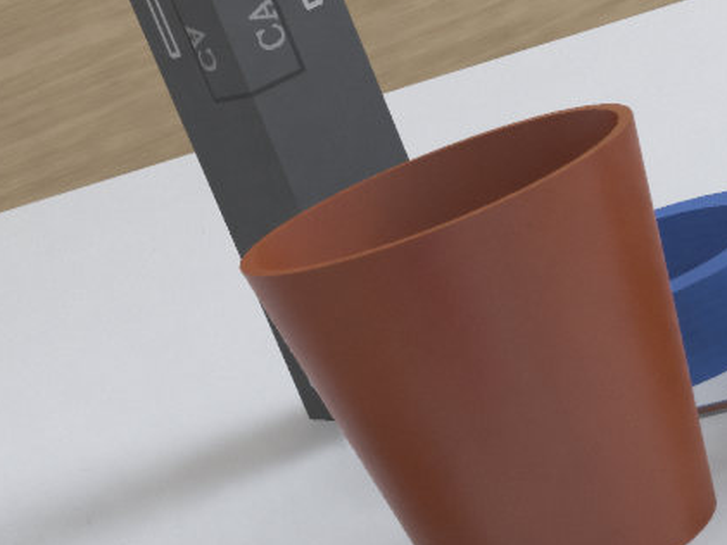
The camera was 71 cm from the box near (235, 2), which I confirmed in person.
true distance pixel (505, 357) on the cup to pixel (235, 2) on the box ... 21.7 cm
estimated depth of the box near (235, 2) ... 71 cm
